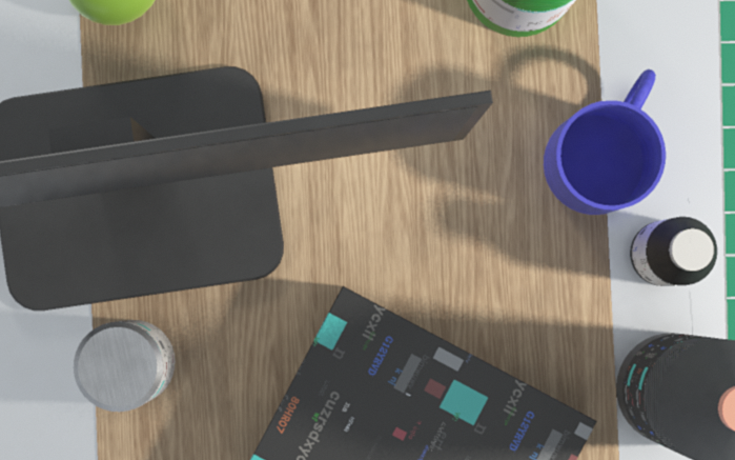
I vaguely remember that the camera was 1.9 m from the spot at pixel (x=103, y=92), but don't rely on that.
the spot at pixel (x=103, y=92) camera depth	1.7 m
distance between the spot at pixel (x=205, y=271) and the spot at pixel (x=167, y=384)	0.1 m
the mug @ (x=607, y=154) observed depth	1.7 m
